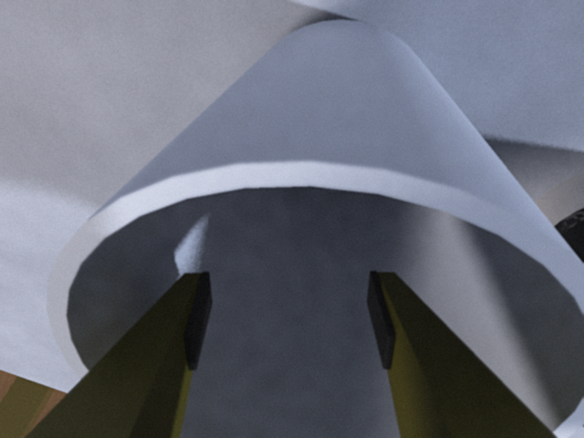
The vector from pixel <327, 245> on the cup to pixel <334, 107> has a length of 8.6 cm.
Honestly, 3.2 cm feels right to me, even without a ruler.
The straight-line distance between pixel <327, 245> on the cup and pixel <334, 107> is 8.6 cm.
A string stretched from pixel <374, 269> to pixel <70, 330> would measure 8.5 cm.
